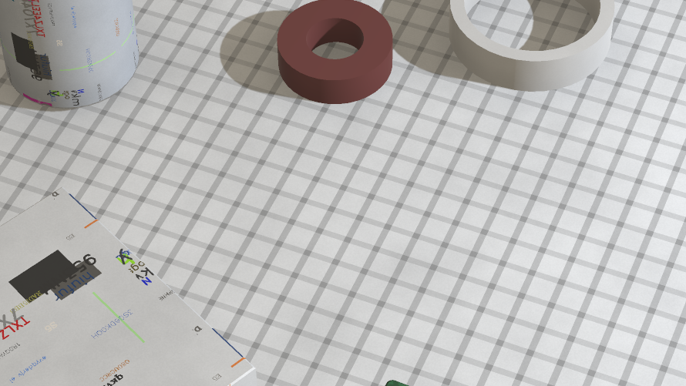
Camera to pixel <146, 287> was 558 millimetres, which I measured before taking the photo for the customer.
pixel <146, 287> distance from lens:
558 millimetres
